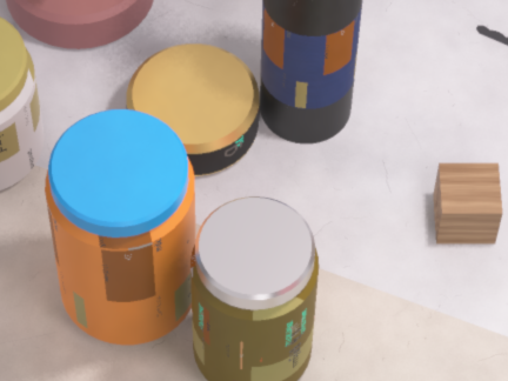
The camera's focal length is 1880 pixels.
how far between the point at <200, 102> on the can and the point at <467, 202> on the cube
180 mm
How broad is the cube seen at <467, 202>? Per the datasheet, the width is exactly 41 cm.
41 cm can't be right. It looks like about 41 mm.
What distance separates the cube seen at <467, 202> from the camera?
1147 mm
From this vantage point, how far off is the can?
1190 mm
